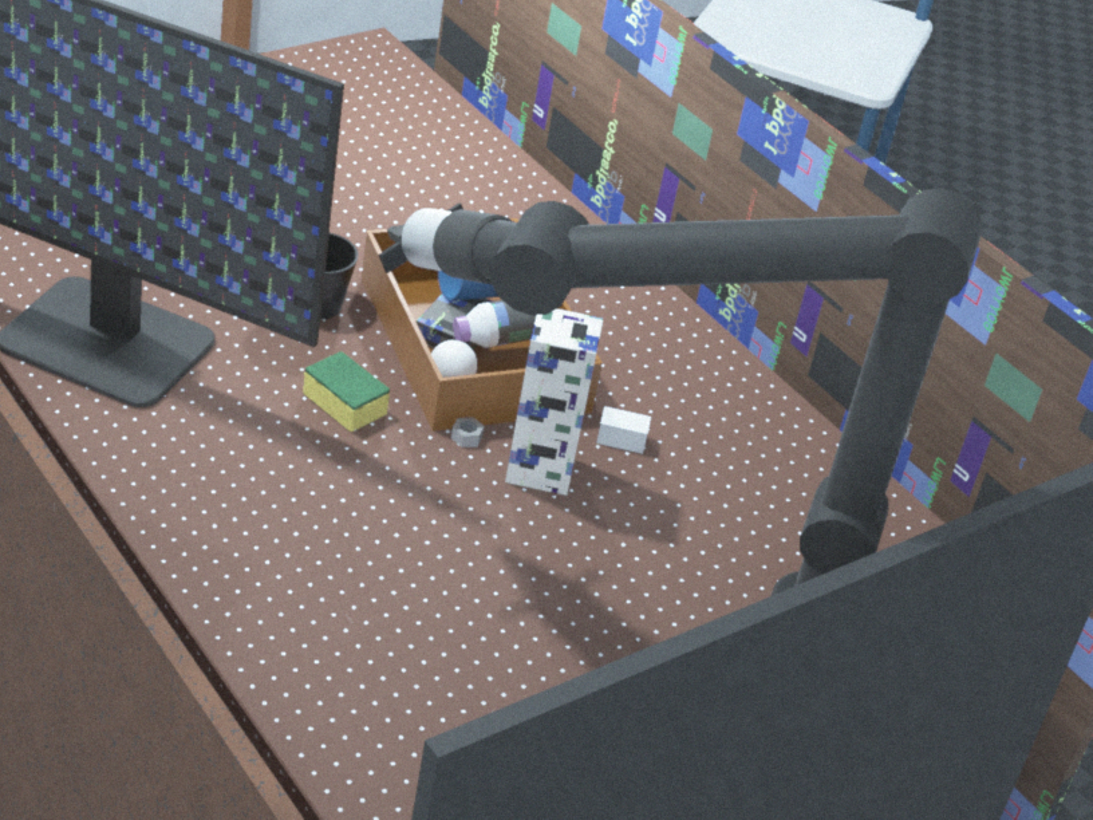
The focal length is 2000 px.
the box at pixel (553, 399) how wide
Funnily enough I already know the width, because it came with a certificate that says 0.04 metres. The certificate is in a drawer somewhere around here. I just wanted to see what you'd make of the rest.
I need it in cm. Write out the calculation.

Actual size = 4.0 cm, as given
So the width is 4.0 cm.
